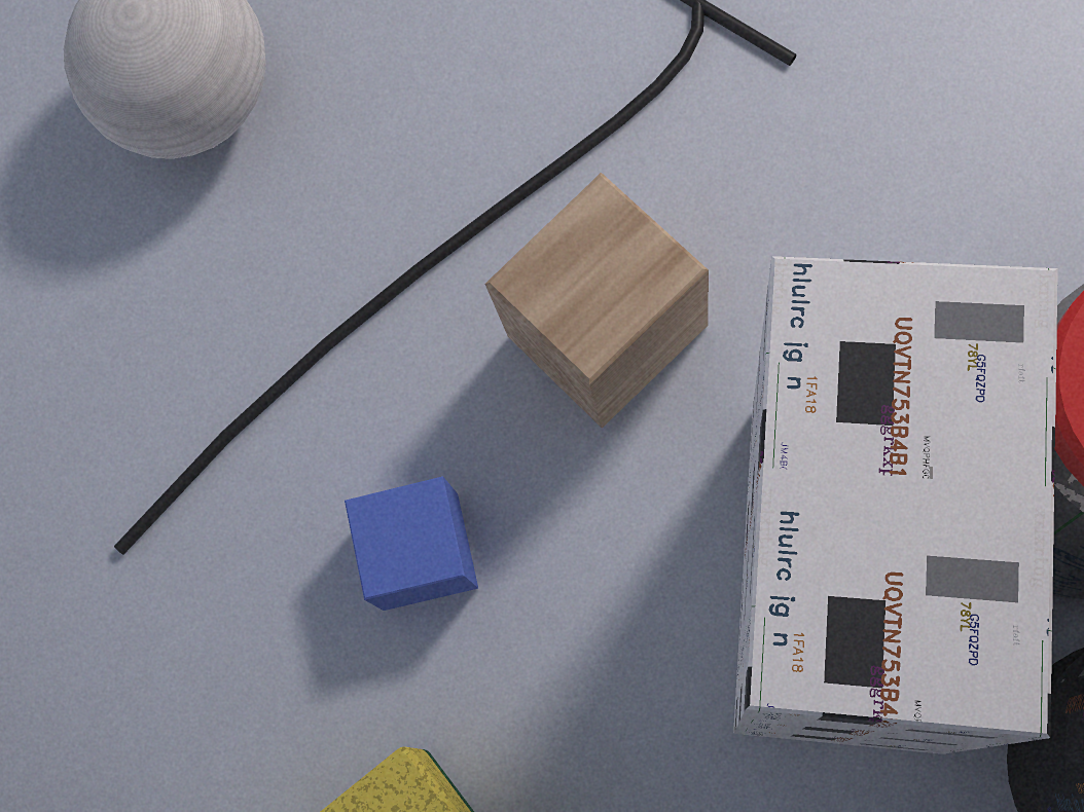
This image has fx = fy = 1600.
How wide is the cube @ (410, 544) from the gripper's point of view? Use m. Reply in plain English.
Something like 0.034 m.

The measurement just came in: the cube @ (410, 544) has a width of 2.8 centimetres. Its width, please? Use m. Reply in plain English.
It's 0.028 m, as stated.

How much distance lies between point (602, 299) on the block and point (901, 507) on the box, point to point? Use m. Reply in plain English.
Straight line: 0.115 m.

